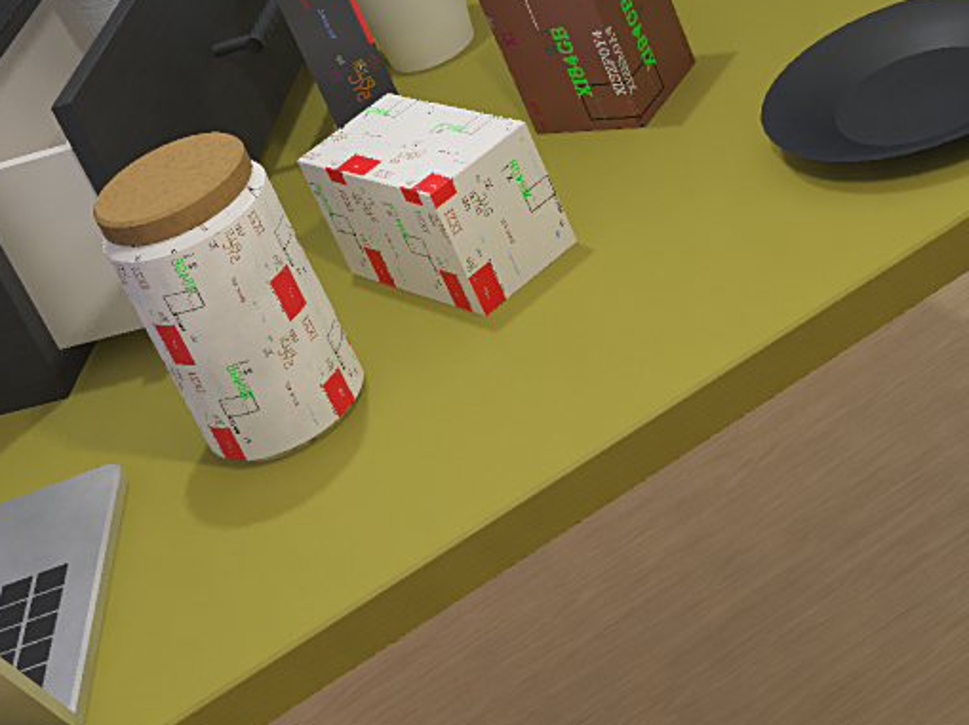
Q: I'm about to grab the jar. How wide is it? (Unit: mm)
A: About 86 mm.
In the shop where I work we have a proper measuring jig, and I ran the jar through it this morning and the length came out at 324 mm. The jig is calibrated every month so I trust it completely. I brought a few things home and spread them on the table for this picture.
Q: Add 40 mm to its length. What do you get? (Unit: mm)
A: 364 mm.
